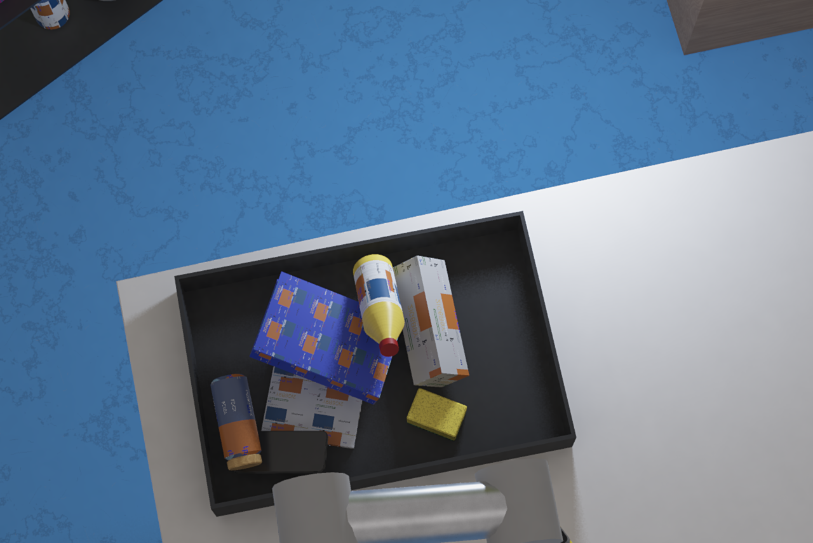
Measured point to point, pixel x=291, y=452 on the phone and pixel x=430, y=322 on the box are 0.31 meters apart.
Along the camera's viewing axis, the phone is 2.58 meters out.
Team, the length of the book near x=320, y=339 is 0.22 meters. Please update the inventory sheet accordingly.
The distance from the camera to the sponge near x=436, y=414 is 2.59 meters.
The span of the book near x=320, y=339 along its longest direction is 0.22 meters.
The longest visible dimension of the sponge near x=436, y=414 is 0.09 meters.
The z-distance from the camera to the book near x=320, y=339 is 2.56 meters.
